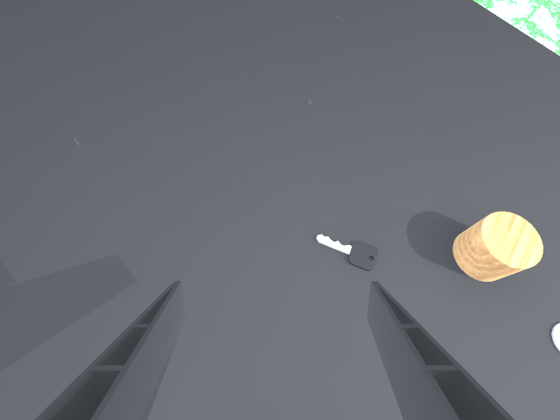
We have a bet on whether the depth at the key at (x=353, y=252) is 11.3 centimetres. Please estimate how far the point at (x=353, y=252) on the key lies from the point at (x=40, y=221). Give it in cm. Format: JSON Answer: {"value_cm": 25.2}
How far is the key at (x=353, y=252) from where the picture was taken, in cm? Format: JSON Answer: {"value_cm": 25.3}
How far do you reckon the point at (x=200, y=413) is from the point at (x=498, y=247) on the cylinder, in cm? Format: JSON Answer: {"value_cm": 22.9}
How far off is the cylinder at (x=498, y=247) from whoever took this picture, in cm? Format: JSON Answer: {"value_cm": 22.2}
